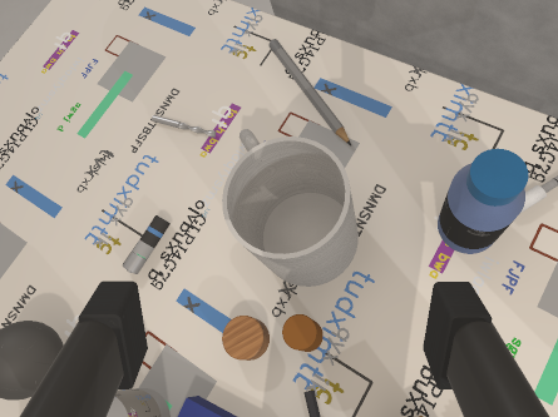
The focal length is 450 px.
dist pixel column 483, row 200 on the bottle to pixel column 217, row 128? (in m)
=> 0.247
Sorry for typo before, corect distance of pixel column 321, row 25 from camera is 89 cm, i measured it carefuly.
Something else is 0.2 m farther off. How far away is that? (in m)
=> 1.09
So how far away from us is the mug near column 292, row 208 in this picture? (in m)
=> 0.373
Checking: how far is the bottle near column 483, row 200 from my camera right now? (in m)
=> 0.255
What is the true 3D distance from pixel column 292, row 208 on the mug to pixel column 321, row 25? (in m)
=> 0.636
